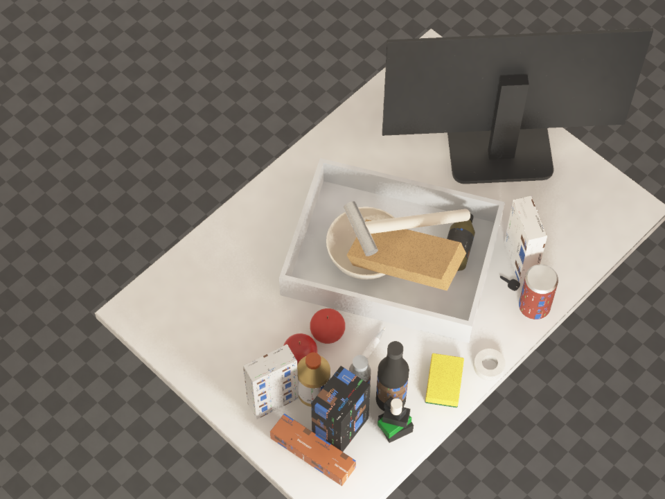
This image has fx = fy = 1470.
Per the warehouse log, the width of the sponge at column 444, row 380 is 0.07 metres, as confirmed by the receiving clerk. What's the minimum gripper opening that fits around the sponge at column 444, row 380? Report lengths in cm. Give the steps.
Physical span = 7.0 cm (as stated)
Answer: 7.0 cm
